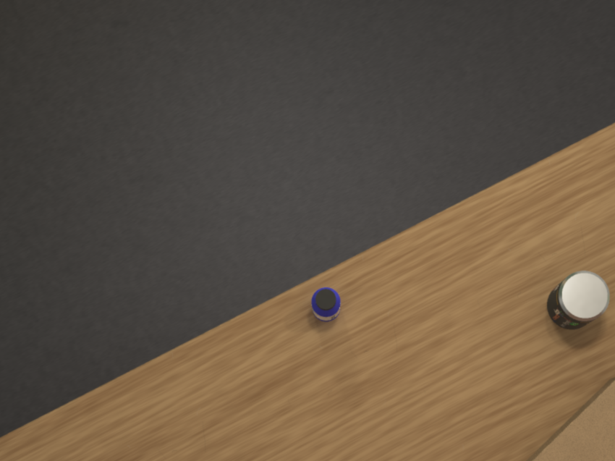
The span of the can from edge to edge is 0.07 meters.
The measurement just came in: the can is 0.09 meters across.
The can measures 0.09 meters across.
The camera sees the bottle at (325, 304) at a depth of 2.27 meters.
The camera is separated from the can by 2.25 meters.
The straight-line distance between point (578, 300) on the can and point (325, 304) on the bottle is 0.46 meters.
